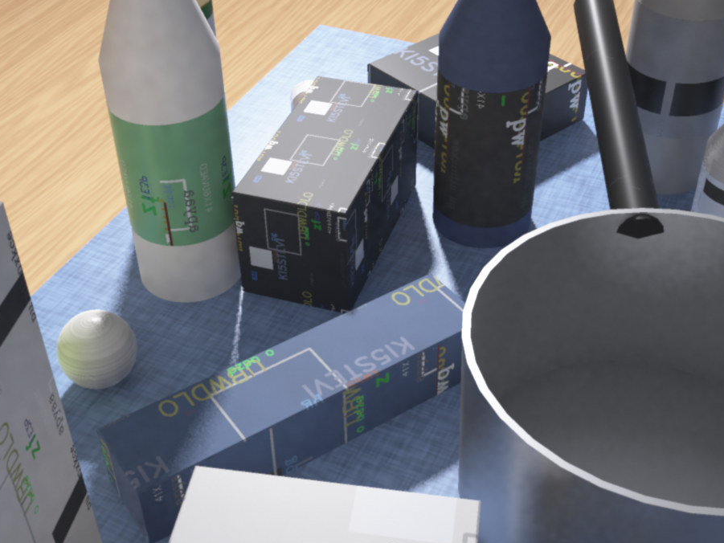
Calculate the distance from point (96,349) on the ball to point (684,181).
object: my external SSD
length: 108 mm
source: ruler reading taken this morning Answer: 365 mm
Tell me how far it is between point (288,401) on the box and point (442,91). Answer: 197 mm
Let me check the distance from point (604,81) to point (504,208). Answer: 93 mm
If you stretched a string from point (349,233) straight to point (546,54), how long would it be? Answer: 138 mm
